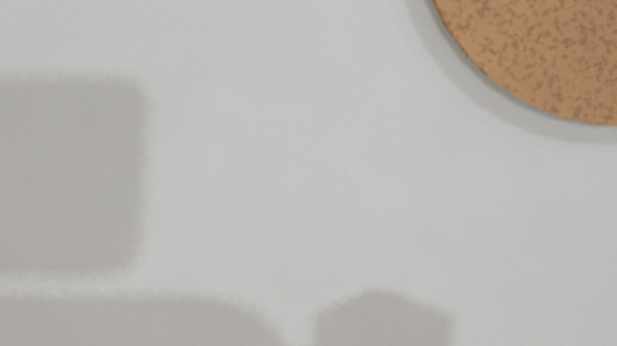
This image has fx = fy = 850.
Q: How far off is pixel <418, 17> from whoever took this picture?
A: 185 millimeters
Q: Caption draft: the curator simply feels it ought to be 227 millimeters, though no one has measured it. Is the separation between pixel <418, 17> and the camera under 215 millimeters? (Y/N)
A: Y
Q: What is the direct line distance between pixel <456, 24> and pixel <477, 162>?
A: 33 millimeters
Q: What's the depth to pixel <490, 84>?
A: 190 millimeters
